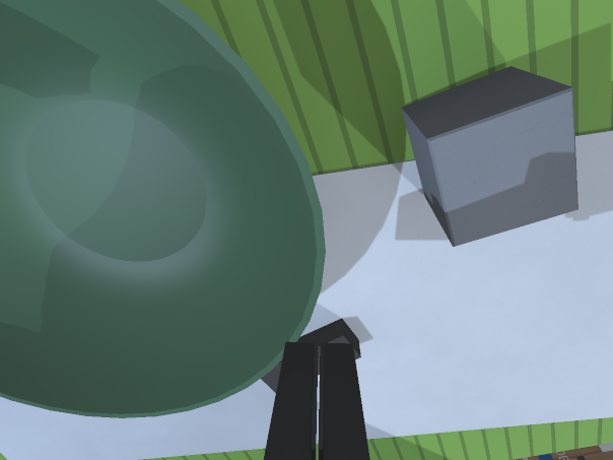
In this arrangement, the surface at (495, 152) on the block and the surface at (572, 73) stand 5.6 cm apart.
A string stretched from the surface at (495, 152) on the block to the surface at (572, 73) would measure 5.6 cm.
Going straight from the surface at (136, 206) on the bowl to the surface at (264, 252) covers 5.5 cm.
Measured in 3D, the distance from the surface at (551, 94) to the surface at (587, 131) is 5.8 cm.
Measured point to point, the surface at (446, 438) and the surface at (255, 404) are 12 cm apart.
